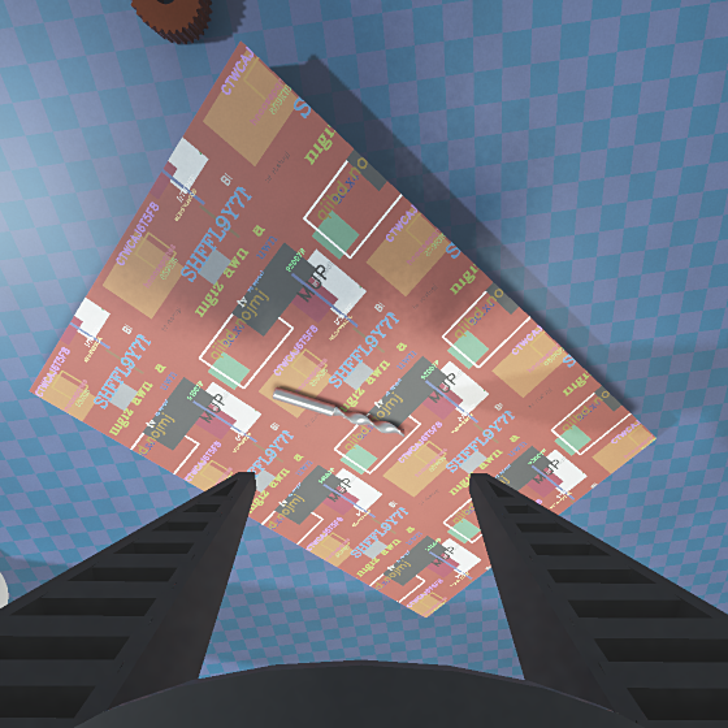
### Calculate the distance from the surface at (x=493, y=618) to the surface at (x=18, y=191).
about 333 millimeters

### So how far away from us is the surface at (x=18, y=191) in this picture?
about 154 millimeters

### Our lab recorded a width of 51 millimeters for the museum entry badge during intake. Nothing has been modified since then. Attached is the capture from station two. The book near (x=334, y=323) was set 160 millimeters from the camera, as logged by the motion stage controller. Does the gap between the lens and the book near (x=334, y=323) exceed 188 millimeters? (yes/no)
no

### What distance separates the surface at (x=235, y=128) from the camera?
about 133 millimeters

